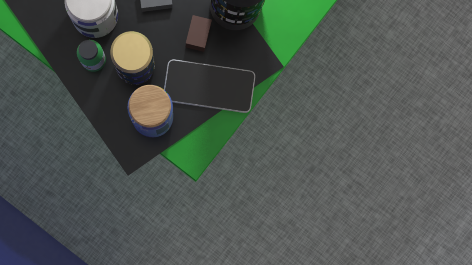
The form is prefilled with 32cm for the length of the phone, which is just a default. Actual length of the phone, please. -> 15cm
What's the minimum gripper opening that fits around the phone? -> 7cm
